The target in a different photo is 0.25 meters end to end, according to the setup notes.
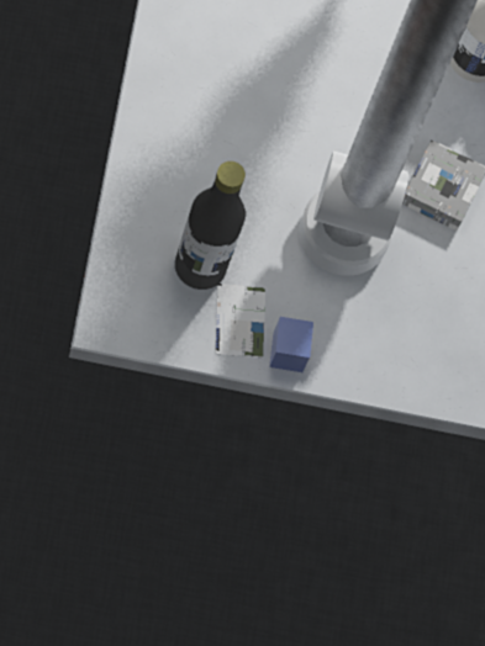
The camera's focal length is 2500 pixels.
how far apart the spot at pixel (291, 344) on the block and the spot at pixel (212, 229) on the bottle About 0.17 meters.
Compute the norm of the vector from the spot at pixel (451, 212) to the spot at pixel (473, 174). About 0.06 meters.
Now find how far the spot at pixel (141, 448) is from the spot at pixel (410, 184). About 0.98 meters.
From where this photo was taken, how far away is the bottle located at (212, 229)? About 2.67 meters.
